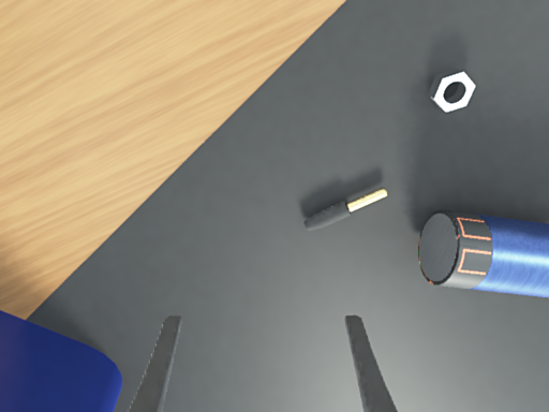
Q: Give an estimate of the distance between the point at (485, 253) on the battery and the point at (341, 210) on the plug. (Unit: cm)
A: 5.9
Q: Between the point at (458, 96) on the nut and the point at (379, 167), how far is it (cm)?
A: 4
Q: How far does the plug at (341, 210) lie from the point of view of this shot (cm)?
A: 16.7
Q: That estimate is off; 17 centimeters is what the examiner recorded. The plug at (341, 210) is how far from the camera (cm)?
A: 17
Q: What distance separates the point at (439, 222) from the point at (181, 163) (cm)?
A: 11.7
